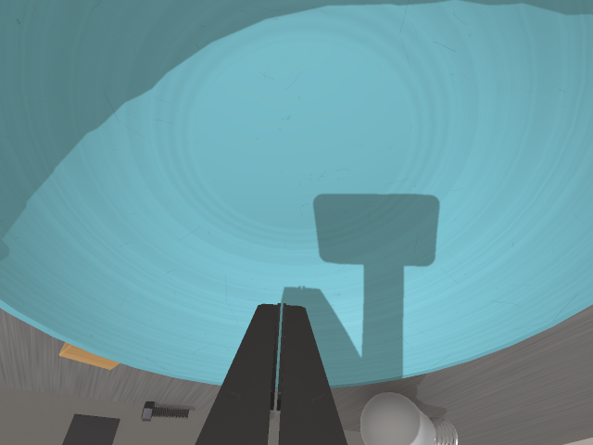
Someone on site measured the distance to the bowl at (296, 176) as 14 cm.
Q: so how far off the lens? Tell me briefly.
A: 14 cm from the camera.
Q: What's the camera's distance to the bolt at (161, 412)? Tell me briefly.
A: 33.7 cm from the camera.
